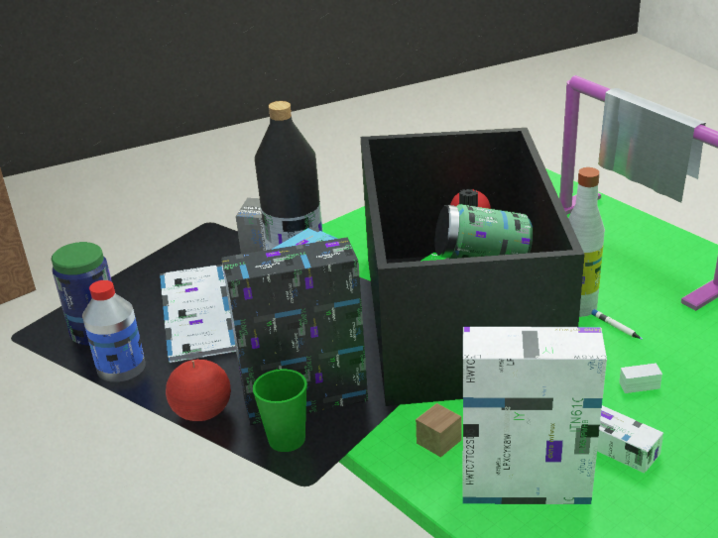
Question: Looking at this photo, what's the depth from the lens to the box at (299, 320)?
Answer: 1.26 m

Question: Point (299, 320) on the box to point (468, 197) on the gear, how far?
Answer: 0.36 m

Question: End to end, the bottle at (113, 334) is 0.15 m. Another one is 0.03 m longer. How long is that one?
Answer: 0.18 m

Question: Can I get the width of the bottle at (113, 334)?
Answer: 0.07 m

